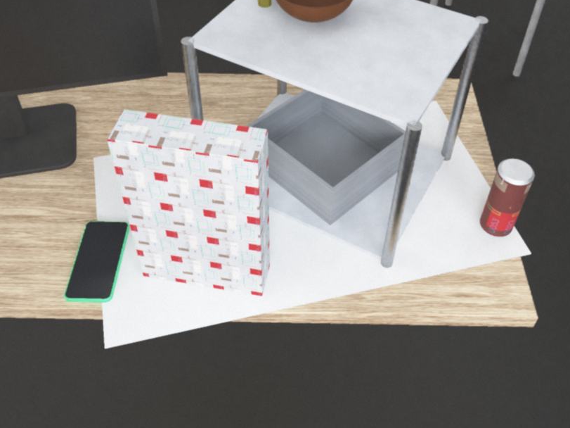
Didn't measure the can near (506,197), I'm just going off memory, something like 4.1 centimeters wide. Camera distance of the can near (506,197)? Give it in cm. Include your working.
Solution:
Actual span ~ 5.1 cm
Edges: (489, 191), (522, 204)
Span in the image = sqrt((522 - 489)**2 + (204 - 191)**2) = 35 px
Focal length ~ 650 px
Distance = focal length * actual span / span in the image = 650 * 5.1 / 35 = 94.7 cm
